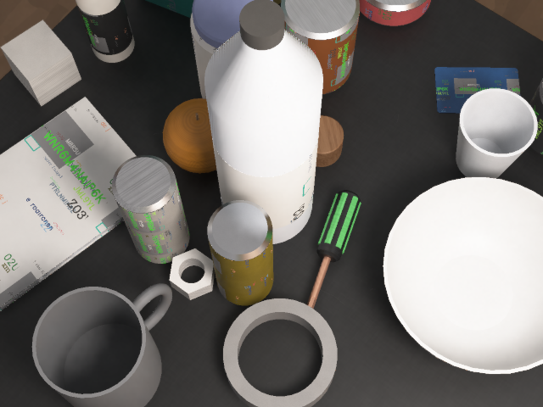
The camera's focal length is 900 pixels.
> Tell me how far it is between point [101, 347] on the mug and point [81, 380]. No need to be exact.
Looks like 3 cm.
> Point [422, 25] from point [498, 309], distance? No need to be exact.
Around 32 cm.
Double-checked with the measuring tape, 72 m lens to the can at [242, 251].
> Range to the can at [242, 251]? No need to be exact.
About 72 cm, going by the photo. Is 72 m a typo?
